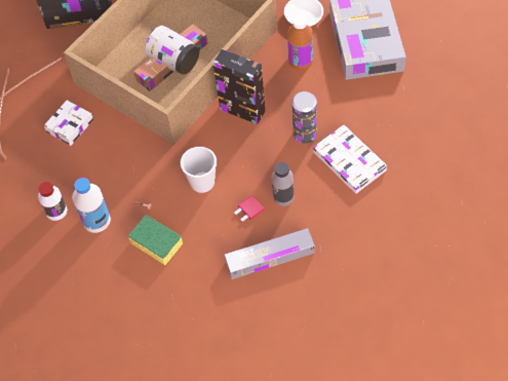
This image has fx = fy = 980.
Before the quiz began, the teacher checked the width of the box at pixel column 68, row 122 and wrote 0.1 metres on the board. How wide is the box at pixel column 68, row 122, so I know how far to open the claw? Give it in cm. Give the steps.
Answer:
Real span ≈ 10.0 cm (as stated)
No estimate is needed, so the answer is 10.0 cm.
